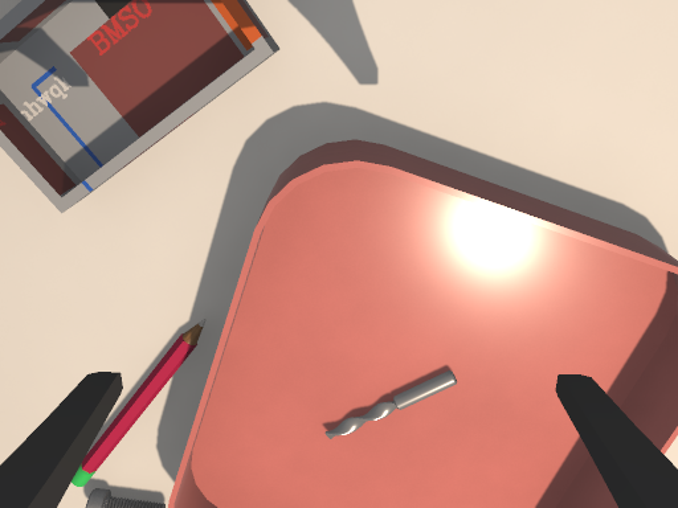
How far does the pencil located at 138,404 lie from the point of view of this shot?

271 millimetres

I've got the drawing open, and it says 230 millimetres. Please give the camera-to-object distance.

230 millimetres

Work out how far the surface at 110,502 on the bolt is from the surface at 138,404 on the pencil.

53 millimetres

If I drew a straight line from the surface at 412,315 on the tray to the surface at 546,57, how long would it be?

99 millimetres

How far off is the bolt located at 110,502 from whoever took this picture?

249 millimetres

